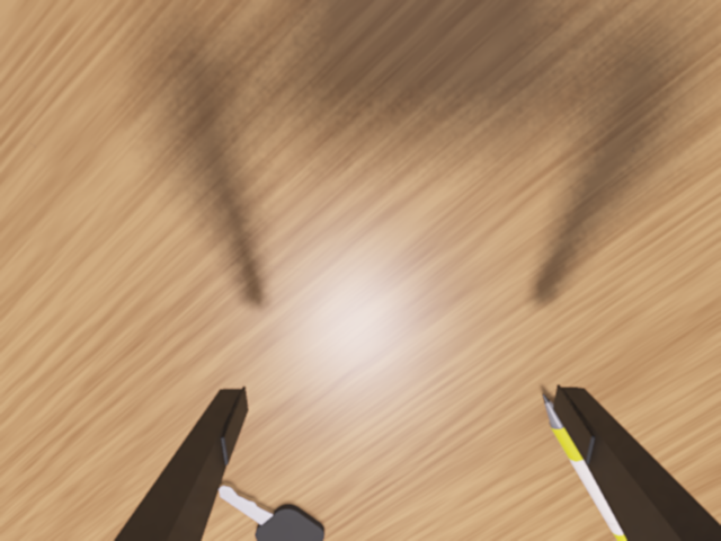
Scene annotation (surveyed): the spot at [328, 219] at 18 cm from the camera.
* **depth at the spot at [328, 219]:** 18 cm.
